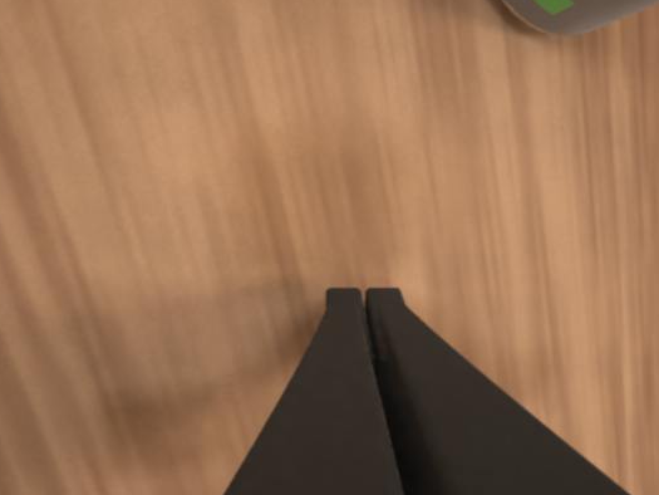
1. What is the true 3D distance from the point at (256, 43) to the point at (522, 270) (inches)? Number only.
3.6
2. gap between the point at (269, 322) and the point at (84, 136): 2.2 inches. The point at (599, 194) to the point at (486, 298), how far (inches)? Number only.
1.9
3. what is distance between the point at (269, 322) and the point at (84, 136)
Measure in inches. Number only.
2.2
